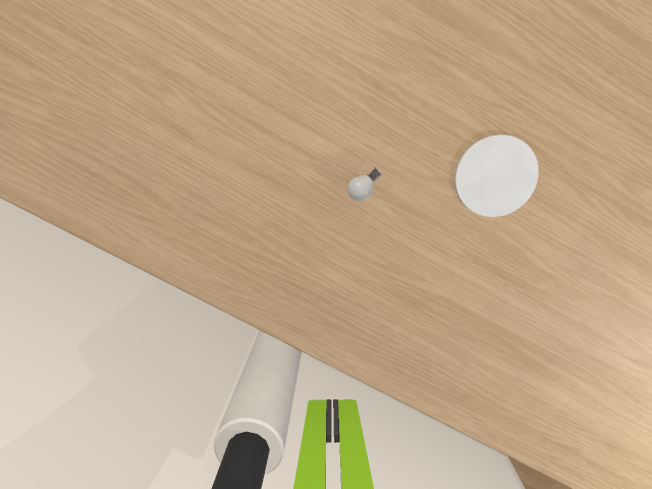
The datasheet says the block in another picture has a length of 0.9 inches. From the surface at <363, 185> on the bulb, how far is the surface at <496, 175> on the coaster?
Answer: About 5.6 inches
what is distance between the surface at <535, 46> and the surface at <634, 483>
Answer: About 22 inches
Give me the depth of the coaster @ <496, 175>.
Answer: About 16.3 inches
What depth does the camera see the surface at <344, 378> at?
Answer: About 36.1 inches
